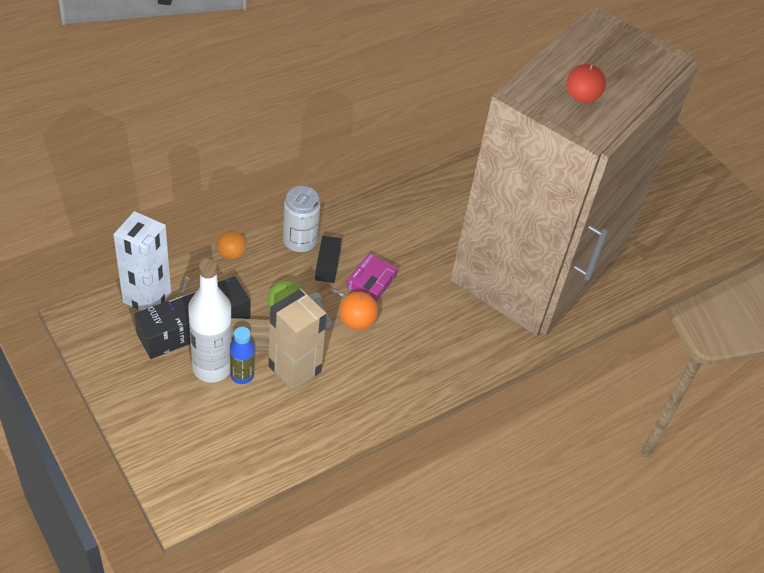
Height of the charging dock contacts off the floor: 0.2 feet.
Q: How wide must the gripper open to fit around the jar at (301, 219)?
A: 0.2 feet
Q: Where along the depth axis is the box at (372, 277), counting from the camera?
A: 7.4 feet
